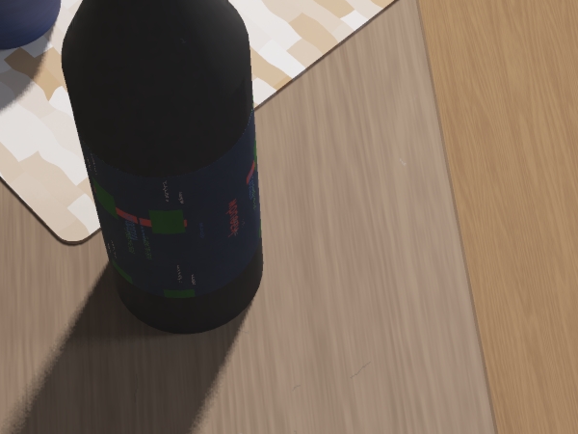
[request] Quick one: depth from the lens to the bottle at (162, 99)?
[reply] 23.3 inches.
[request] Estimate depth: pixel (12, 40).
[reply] 33 inches.
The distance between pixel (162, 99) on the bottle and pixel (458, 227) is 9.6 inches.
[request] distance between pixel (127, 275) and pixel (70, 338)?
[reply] 2.3 inches.
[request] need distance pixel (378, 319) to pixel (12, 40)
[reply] 9.9 inches.
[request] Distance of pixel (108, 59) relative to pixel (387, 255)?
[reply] 9.5 inches.
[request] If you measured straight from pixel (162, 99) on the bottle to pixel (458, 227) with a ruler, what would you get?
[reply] 9.6 inches.
